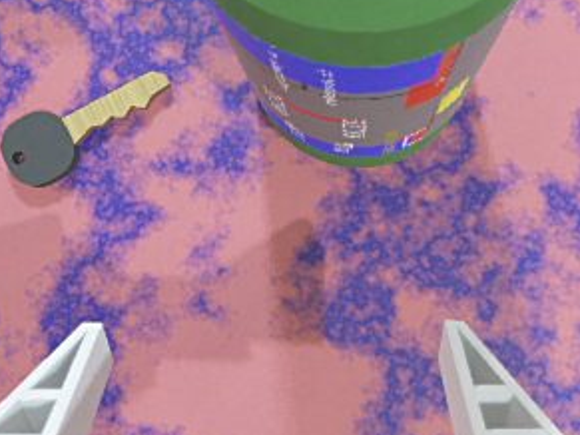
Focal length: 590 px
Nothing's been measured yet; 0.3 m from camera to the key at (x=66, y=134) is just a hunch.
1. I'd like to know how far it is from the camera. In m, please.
0.18 m
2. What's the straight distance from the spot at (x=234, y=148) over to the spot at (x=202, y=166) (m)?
0.01 m
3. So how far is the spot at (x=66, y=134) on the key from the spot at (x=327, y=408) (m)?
0.11 m
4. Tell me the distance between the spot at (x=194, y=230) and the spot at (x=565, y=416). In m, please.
0.12 m
